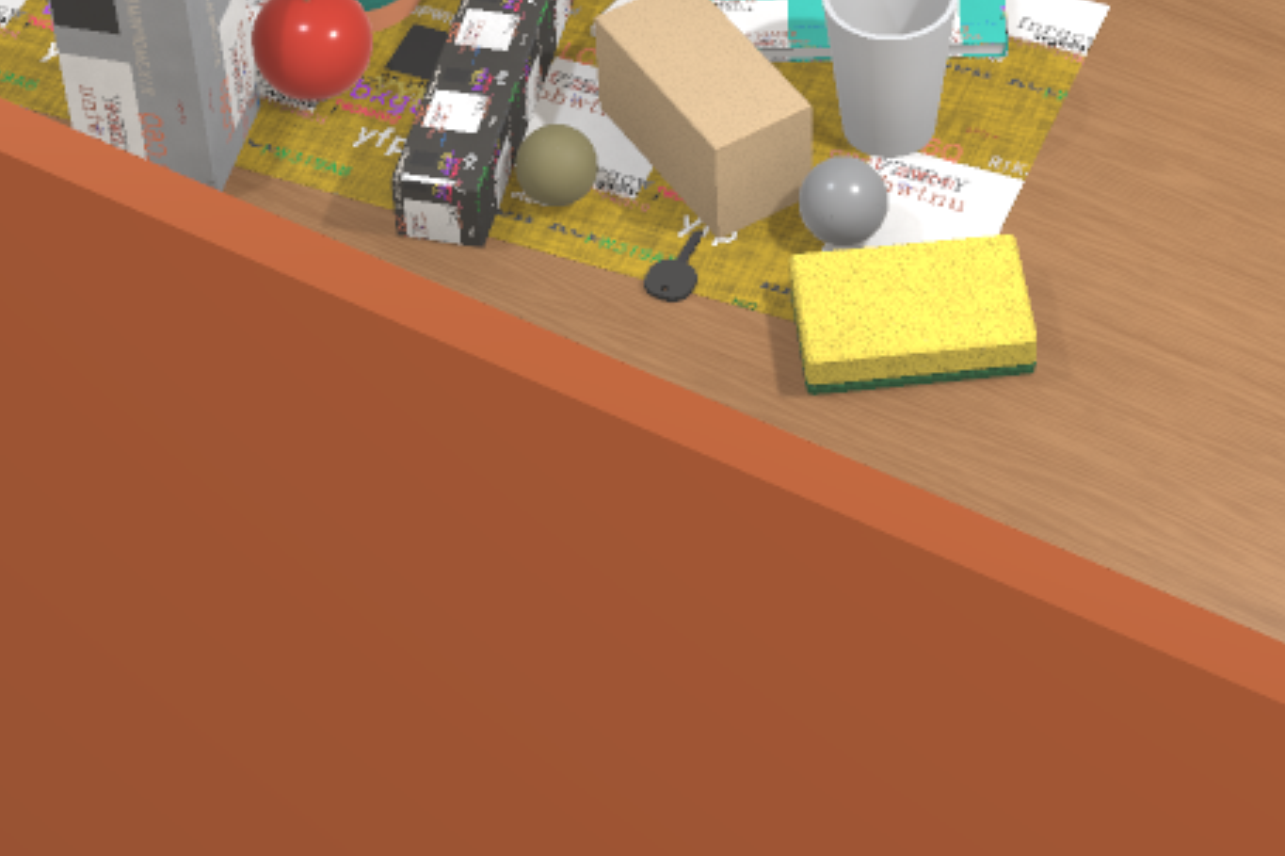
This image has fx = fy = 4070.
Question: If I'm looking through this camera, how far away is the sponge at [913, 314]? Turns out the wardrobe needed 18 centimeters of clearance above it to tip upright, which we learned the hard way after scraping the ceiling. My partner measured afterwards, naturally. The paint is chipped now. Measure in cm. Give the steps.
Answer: Actual size ≈ 10.9 cm
Edge pixels: (797, 325), (1030, 302)
Size in the image = √((1030 - 797)² + (325 - 302)²) = 234 px
Depth = focal length · actual size / size in the image = 4070 · 10.9 / 234 = 189.6 cm
